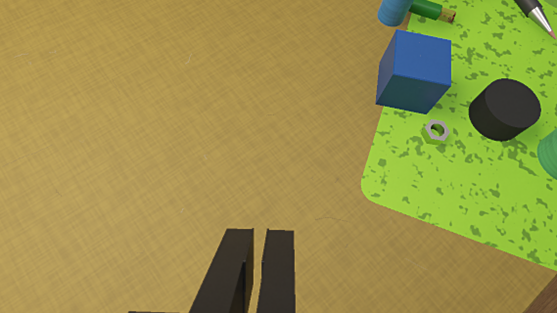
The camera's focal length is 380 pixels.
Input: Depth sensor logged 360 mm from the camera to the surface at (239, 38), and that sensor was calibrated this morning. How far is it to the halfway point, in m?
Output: 0.18
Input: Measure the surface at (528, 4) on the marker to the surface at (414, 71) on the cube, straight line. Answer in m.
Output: 0.196
